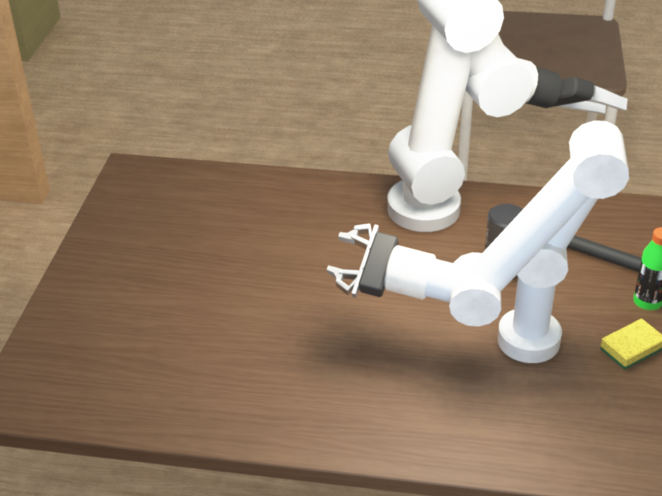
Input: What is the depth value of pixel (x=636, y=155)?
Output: ~11.2 ft.
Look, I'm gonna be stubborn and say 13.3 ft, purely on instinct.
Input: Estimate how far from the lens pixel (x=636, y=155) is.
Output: ~11.2 ft.
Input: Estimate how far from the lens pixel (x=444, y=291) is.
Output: ~5.3 ft.
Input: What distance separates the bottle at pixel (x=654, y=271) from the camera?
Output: ~5.7 ft.
